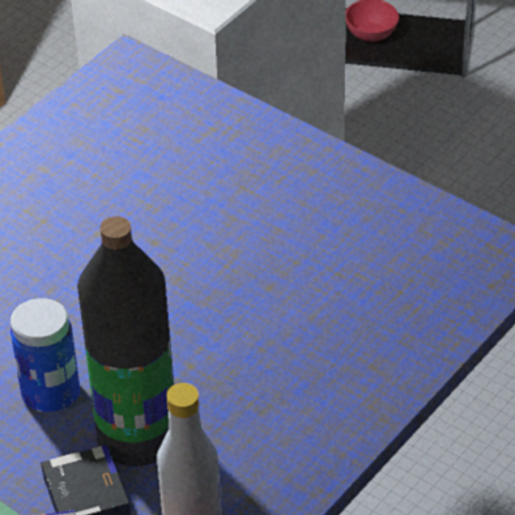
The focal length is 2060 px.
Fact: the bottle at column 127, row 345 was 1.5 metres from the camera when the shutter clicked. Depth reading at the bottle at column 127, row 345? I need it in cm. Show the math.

Depth = 150.0 cm (as stated)
So the depth is 150.0 cm.
